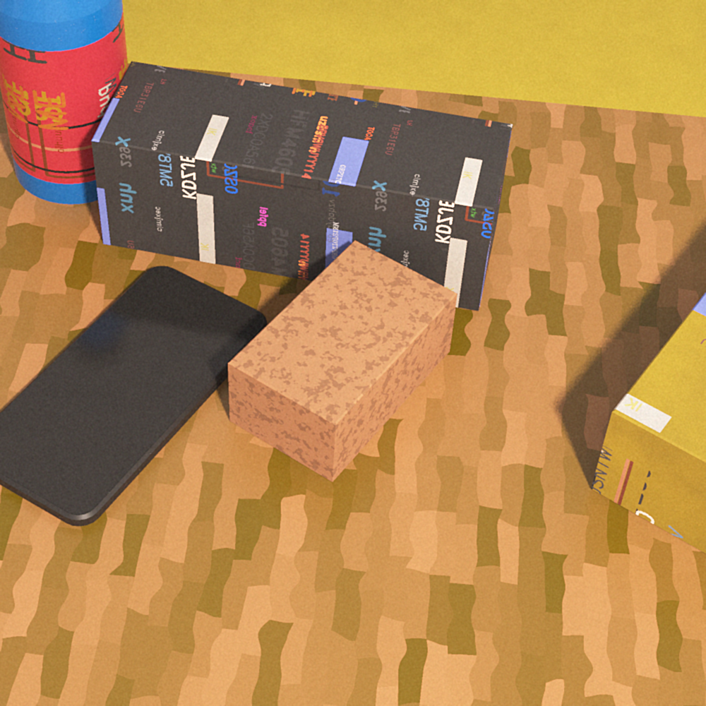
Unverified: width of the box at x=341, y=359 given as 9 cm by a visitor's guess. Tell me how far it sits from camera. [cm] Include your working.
Actual size: about 7.3 cm
Endpoints: (286, 306), (398, 406)
Size in the image = sqrt((398 - 286)^2 + (406 - 306)^2) = 150 px
Focal length: about 1490 px
Depth = focal length * actual size / size in the image = 1490 * 7.3 / 150 = 72.5 cm
